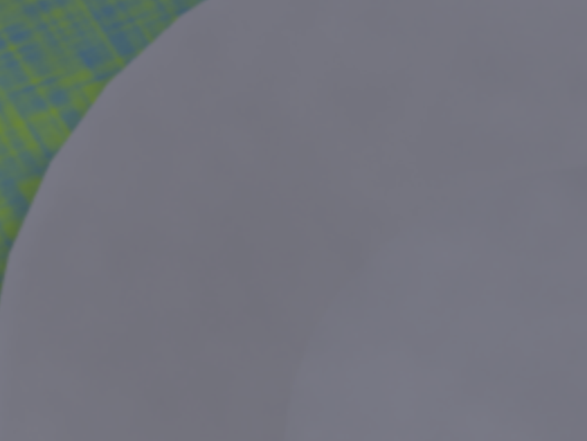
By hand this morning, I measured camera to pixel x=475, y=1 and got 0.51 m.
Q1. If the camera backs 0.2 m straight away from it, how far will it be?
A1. 0.71 m

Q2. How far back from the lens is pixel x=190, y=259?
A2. 0.479 m

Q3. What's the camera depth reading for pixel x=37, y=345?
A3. 0.457 m

